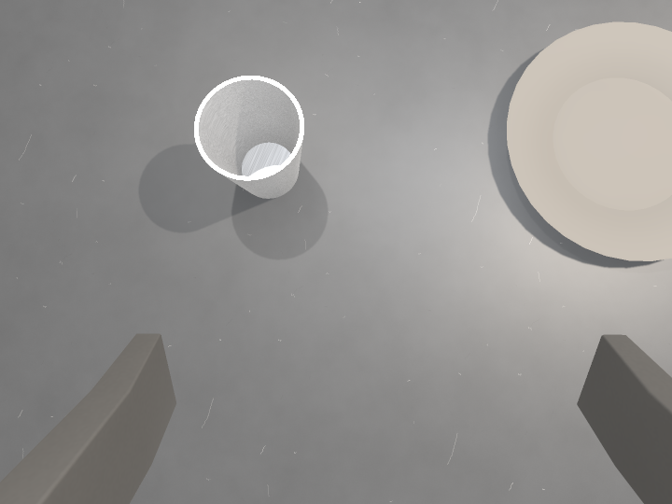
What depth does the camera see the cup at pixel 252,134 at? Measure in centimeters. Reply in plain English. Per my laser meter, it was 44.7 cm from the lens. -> 44.7 cm from the camera.
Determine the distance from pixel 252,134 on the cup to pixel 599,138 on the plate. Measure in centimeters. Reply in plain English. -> 35.8 cm
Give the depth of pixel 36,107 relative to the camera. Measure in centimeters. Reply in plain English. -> That's 47.9 cm.
